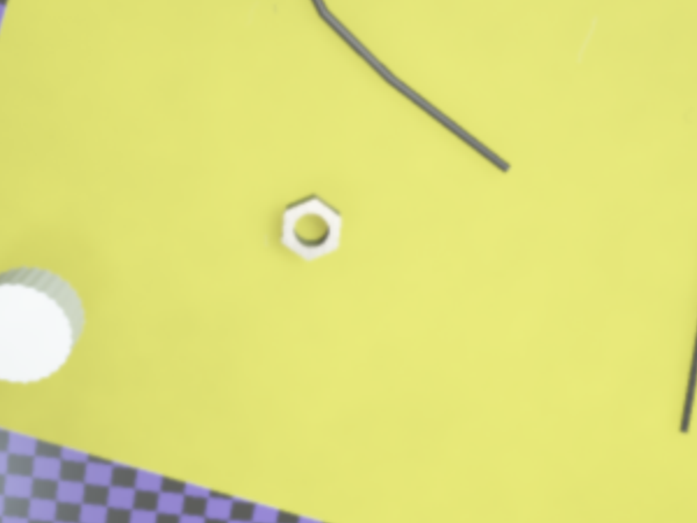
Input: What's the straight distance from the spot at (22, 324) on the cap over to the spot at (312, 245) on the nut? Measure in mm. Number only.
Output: 100
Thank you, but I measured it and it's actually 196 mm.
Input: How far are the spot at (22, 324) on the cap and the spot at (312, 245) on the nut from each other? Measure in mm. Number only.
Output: 196
